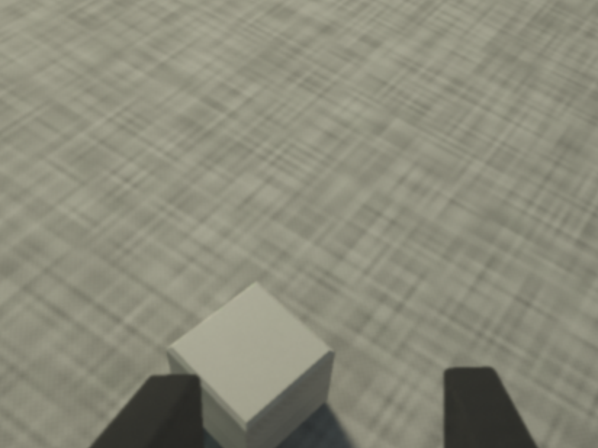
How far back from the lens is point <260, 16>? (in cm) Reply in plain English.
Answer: That's 27 centimeters.
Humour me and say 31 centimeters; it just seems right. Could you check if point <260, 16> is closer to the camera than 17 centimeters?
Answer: No.
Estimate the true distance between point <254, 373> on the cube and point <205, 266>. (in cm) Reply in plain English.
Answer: Estimated: 5 centimeters.
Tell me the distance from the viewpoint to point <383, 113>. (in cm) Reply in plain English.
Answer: 24 centimeters, roughly.
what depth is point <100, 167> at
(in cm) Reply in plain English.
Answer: It's roughly 22 centimeters from the lens.
